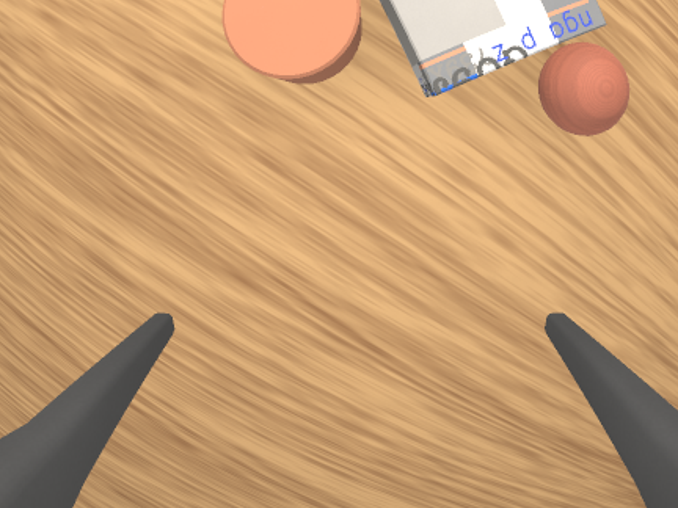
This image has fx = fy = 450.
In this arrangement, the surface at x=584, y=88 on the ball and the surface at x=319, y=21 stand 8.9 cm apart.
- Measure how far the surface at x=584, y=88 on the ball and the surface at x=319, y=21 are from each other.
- From what you told me, 8.9 cm.
